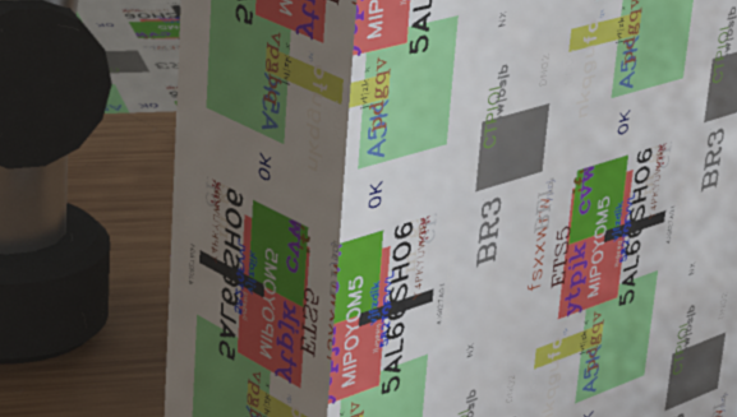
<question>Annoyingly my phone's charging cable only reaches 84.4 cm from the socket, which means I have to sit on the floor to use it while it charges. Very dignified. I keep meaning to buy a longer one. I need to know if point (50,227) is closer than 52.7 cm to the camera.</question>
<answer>no</answer>
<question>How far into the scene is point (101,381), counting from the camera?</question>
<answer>approx. 73.5 cm</answer>
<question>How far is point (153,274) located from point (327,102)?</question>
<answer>approx. 34 cm</answer>
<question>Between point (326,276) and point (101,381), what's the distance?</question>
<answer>approx. 25.3 cm</answer>
